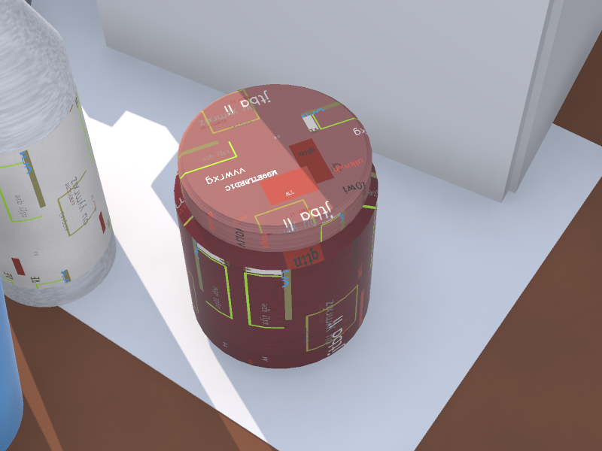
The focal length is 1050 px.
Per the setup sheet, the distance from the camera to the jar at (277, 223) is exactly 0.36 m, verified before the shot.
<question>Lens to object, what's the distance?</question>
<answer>0.36 m</answer>
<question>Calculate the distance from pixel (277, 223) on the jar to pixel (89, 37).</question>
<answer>0.242 m</answer>
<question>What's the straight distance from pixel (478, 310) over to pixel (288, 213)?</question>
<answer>0.128 m</answer>
